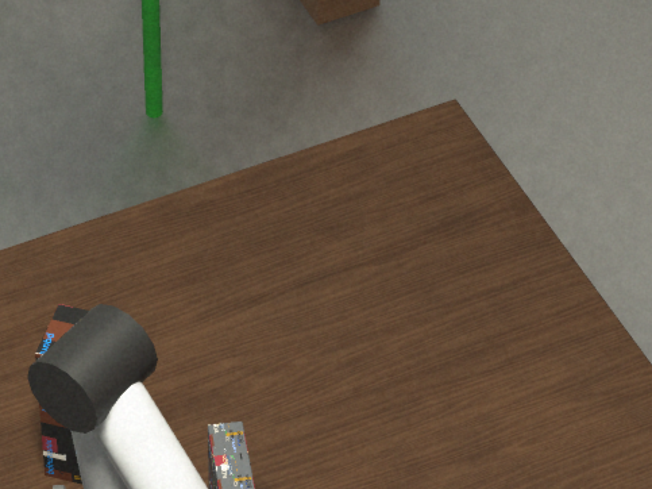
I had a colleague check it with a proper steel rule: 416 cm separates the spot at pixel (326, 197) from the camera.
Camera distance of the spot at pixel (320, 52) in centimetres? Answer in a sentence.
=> The camera is separated from the spot at pixel (320, 52) by 589 cm.
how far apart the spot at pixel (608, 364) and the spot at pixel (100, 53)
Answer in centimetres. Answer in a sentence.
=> A string stretched from the spot at pixel (608, 364) to the spot at pixel (100, 53) would measure 214 cm.
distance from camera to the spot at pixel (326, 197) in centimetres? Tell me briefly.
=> The depth of the spot at pixel (326, 197) is 416 cm.
